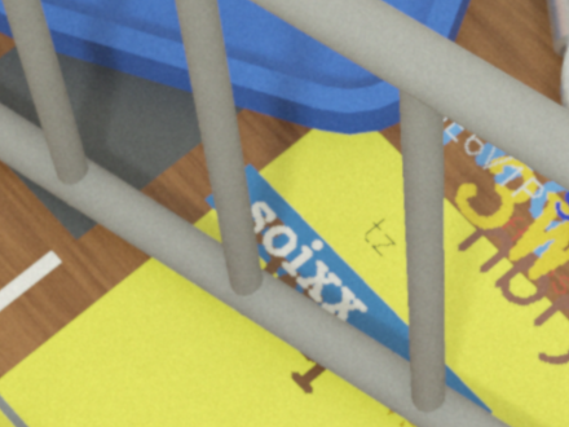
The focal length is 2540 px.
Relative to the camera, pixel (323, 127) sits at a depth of 21.9 inches.
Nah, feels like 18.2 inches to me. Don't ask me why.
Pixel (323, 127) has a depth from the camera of 21.9 inches.
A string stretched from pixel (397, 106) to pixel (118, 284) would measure 2.8 inches.
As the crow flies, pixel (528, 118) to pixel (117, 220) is 7 inches.
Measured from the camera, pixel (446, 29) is 21.8 inches away.
